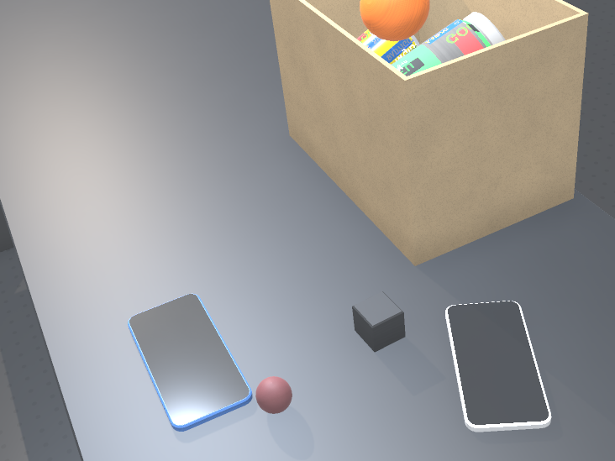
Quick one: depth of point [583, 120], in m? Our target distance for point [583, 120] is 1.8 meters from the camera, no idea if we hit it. 2.332 meters
